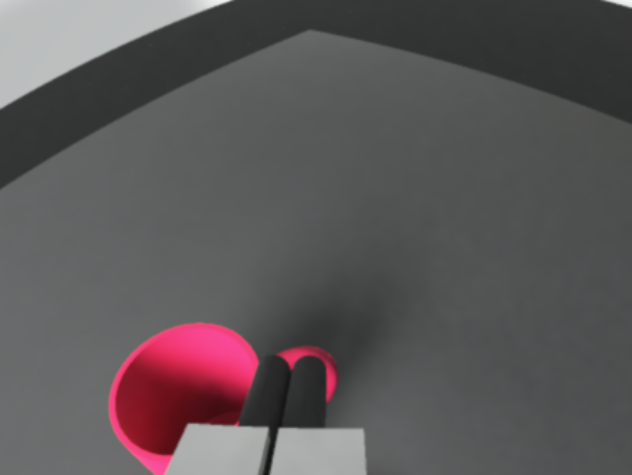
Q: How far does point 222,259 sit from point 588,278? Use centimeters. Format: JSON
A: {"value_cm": 28.9}
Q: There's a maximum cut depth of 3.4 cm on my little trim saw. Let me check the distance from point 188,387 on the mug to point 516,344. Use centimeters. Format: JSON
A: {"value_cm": 20.5}
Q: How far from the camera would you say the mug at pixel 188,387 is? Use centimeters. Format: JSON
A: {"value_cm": 26.5}
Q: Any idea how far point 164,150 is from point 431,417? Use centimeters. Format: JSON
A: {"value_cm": 44}
